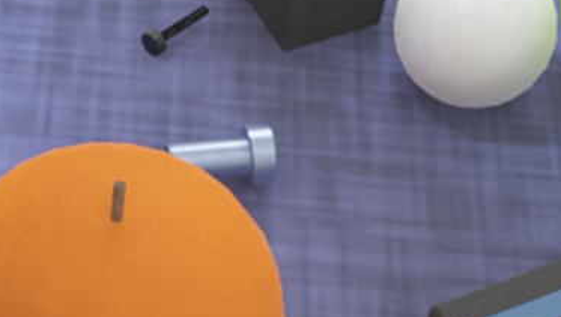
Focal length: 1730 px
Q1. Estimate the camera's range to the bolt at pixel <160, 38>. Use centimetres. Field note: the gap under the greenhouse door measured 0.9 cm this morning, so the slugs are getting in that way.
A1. 46.2

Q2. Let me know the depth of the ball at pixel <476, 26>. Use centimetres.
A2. 43.8

